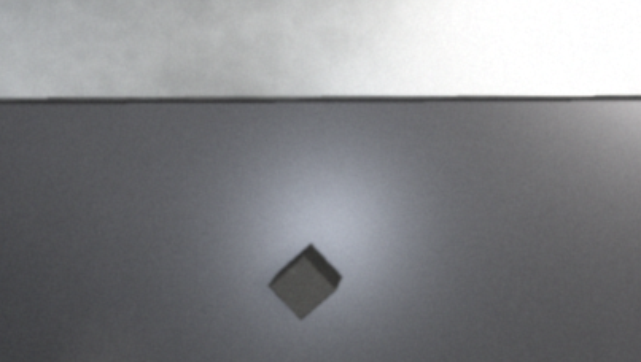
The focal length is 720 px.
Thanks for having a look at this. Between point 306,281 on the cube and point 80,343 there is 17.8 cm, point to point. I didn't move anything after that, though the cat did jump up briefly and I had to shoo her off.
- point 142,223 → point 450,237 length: 20.5 cm.
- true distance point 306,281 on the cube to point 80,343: 17.8 cm.
